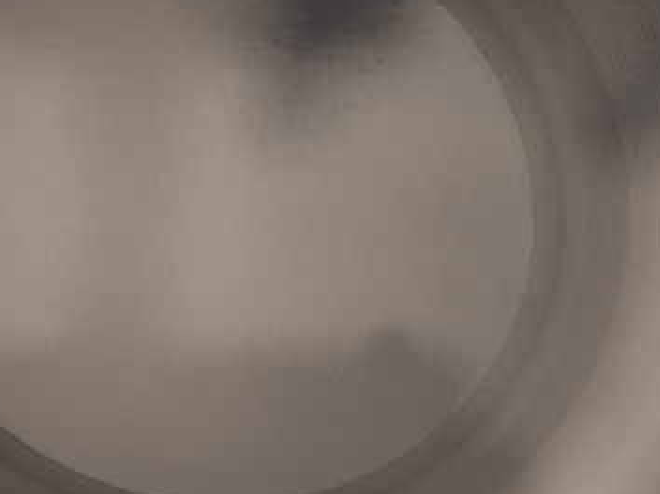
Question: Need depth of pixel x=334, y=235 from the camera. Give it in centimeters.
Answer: 16 cm

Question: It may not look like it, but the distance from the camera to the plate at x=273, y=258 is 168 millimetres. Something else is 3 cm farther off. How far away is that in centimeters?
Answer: 19.8 cm

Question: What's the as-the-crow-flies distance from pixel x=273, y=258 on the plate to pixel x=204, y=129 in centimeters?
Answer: 2.3 cm

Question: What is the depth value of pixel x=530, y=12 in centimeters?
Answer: 14.7 cm

